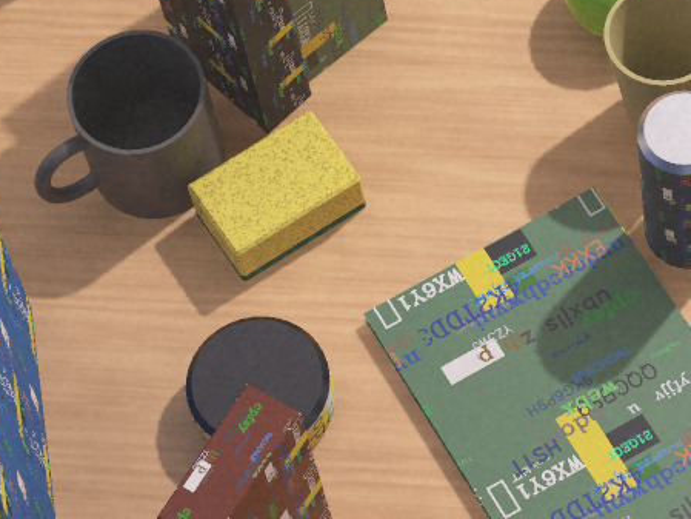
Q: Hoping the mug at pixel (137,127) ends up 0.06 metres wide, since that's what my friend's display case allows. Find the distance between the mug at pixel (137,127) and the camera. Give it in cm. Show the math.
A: Actual size ≈ 10.4 cm
Edges: (68, 104), (223, 160)
Size in the image = sqrt((223 - 68)^2 + (160 - 104)^2) = 165 px
Focal length ≈ 3710 px
Depth = focal length * actual size / size in the image = 3710 * 10.4 / 165 = 233.8 cm
